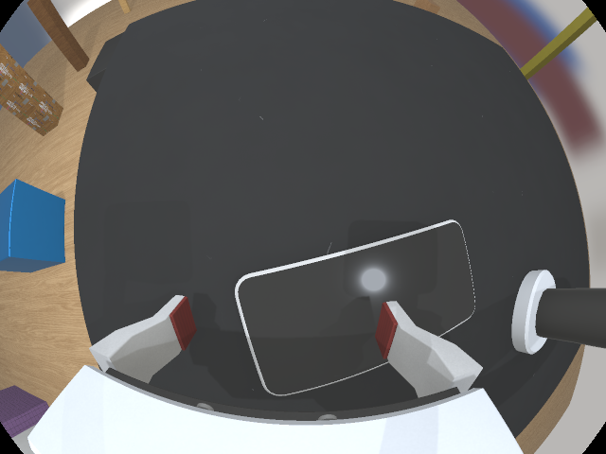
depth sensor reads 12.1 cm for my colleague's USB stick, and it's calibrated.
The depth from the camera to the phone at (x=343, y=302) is 11.5 cm.
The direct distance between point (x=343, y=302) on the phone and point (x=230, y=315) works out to 6.3 cm.
